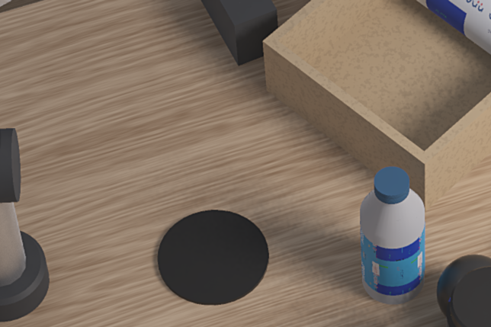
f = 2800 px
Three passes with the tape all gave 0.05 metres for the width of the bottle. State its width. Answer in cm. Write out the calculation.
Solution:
Actual size ≈ 5.0 cm (given)
No estimate is needed, so the answer is 5.0 cm.
